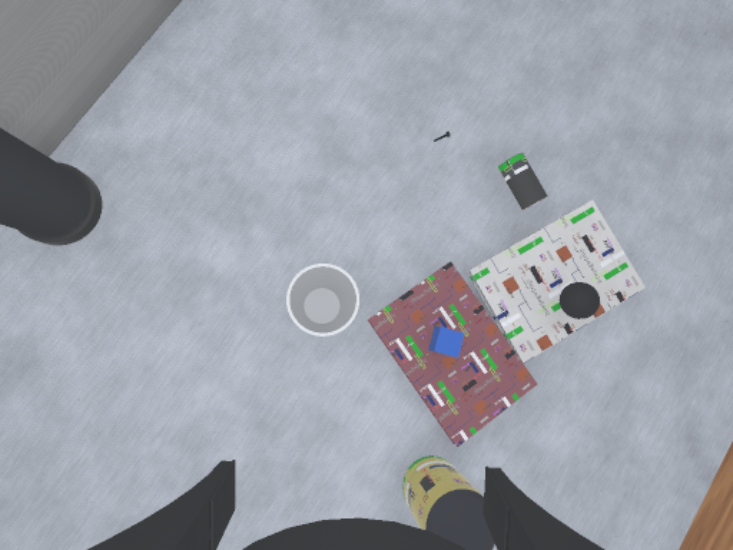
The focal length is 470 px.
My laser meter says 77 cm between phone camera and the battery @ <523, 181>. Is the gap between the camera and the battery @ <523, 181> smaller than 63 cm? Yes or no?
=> No.
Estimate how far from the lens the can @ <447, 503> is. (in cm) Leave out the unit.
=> 57
